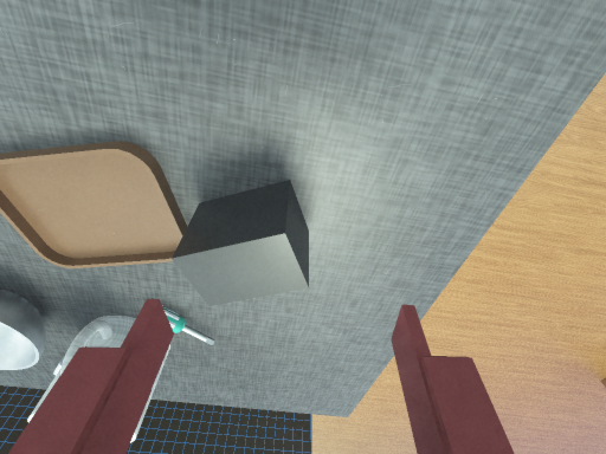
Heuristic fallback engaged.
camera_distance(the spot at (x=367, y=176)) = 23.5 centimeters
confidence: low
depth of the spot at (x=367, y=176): 21.3 centimeters.
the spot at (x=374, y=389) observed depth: 214.5 centimeters.
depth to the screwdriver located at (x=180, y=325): 30.7 centimeters.
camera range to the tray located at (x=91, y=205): 22.7 centimeters.
